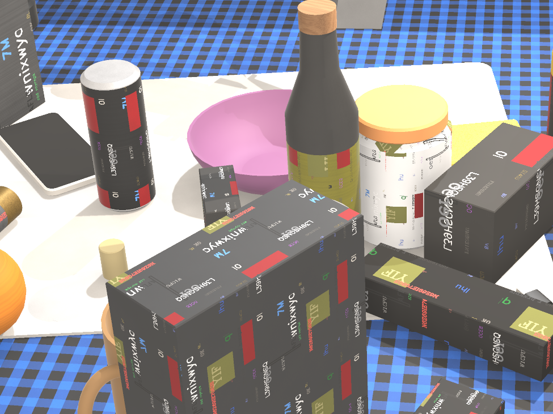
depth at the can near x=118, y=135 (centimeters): 116
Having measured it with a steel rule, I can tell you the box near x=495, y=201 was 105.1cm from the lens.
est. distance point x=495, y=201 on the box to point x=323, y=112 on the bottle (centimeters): 15.8
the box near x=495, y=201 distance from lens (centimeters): 105.1
